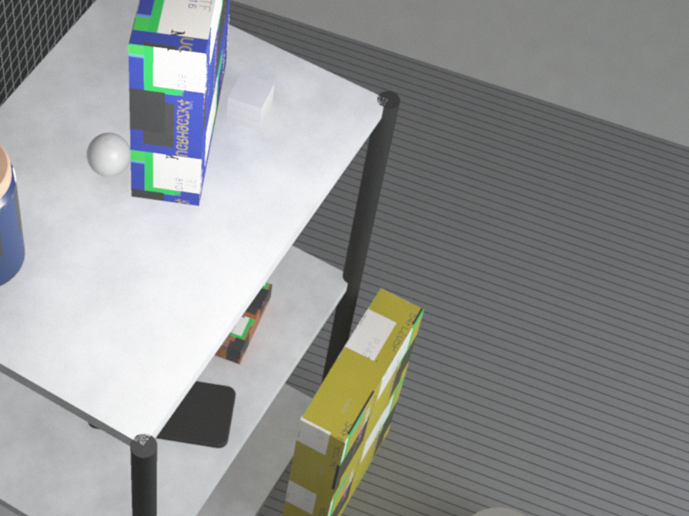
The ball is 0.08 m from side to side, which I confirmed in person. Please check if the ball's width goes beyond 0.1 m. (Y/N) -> N
